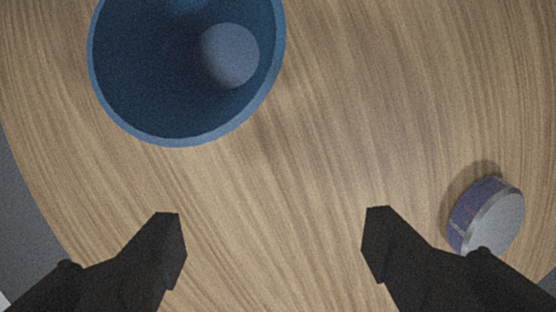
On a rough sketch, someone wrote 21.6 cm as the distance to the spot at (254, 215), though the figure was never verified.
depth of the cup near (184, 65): 14.1 cm
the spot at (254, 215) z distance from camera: 19.2 cm
